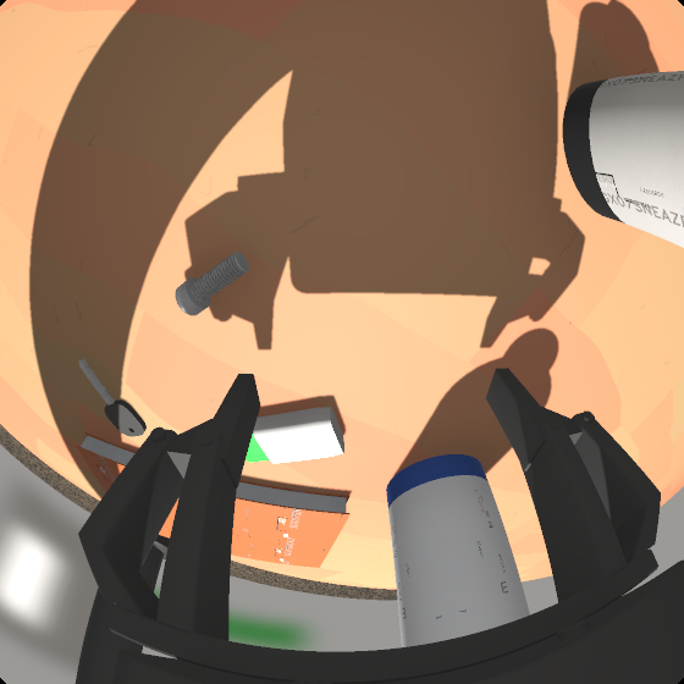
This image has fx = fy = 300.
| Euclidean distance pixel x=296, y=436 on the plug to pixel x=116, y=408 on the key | 10.6 centimeters |
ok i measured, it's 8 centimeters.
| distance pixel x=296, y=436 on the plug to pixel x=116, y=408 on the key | 8 centimeters |
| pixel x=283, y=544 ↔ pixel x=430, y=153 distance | 19 centimeters |
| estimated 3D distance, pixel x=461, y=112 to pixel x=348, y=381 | 8.2 centimeters |
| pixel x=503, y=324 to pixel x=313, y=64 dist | 8.8 centimeters |
